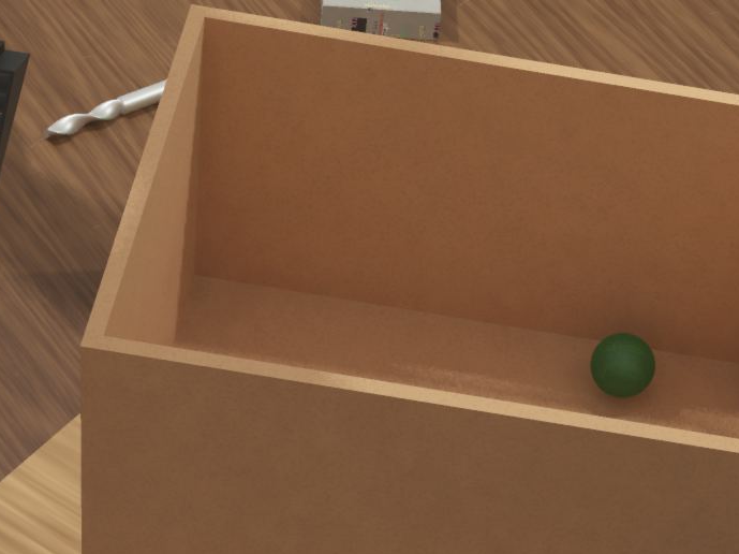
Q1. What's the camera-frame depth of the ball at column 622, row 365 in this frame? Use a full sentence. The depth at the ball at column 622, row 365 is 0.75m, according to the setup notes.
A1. The range from the camera to the ball at column 622, row 365 is 0.75m.

